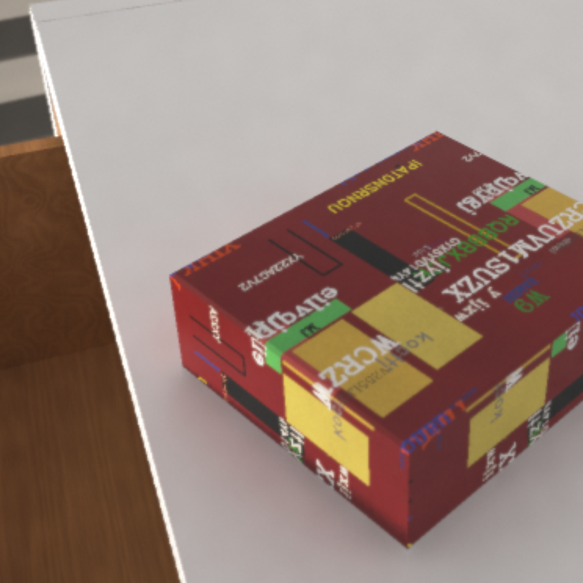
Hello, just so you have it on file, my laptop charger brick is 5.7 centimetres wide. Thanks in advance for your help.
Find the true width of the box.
around 8.8 centimetres
